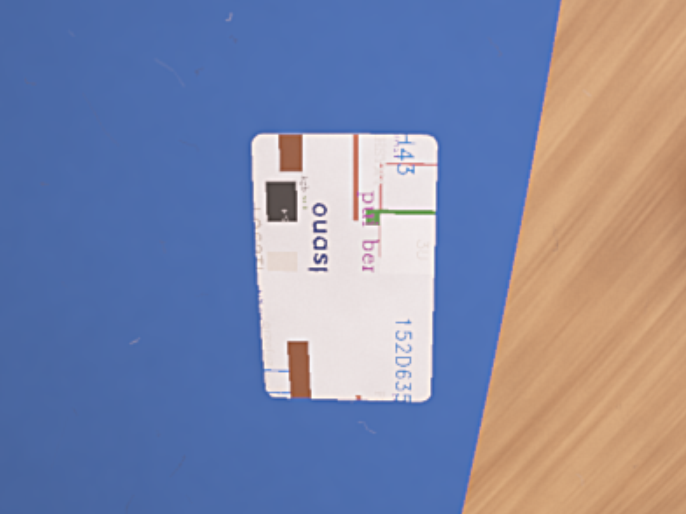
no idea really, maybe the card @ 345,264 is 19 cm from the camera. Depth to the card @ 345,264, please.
21.9 cm

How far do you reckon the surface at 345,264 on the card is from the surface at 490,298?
4.6 cm

